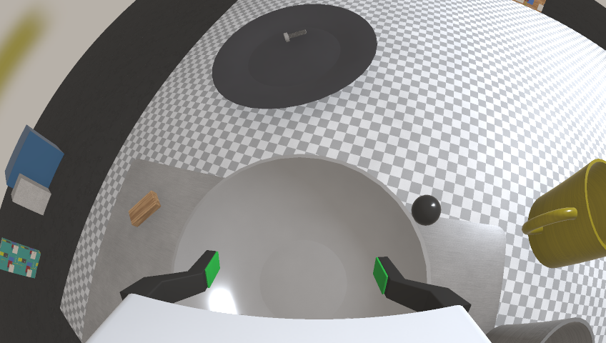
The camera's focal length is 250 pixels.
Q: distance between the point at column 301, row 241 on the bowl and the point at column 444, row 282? 140 millimetres
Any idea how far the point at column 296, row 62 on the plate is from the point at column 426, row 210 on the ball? 258 millimetres
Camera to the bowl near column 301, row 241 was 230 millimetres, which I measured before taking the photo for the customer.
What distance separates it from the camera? 230 millimetres
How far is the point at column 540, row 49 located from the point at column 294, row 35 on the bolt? 458 millimetres
